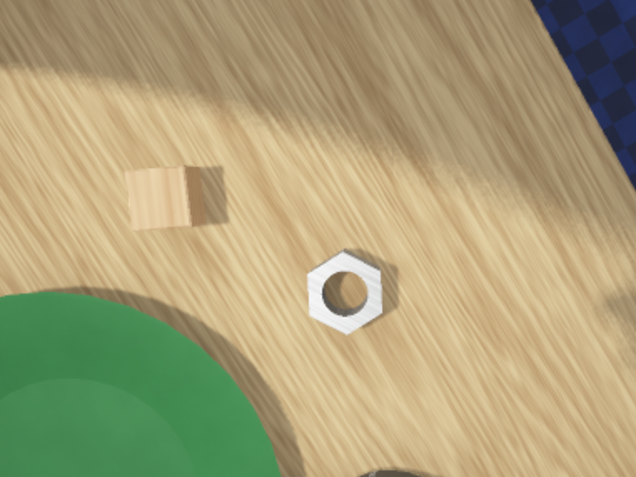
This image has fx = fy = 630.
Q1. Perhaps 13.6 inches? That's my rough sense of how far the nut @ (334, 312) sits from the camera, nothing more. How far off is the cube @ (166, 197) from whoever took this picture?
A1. 12.8 inches.

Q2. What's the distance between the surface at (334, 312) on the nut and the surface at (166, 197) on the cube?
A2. 4.2 inches.

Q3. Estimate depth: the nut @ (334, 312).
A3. 13.3 inches.

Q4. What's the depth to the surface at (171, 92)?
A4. 13.8 inches.

